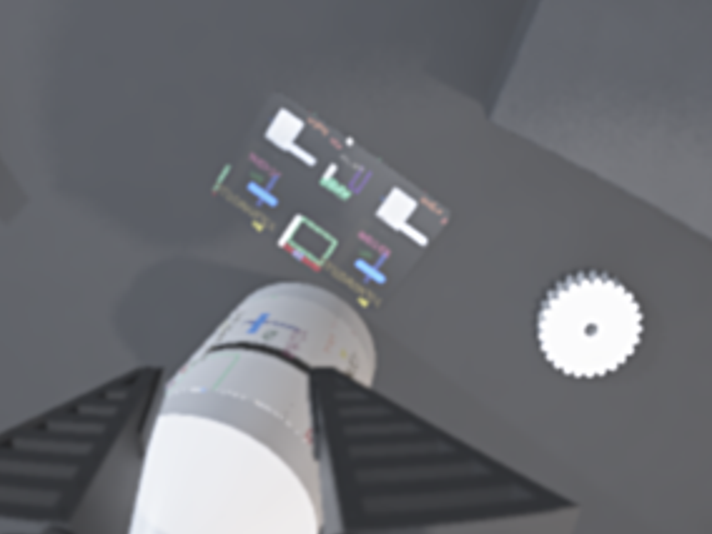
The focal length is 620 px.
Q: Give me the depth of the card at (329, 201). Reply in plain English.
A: The card at (329, 201) sits about 24.8 cm away.
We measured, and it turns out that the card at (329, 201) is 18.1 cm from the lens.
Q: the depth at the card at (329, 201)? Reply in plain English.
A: Based on your figure, 18.1 cm.
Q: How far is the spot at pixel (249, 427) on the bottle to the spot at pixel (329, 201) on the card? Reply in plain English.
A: Straight line: 8 cm.
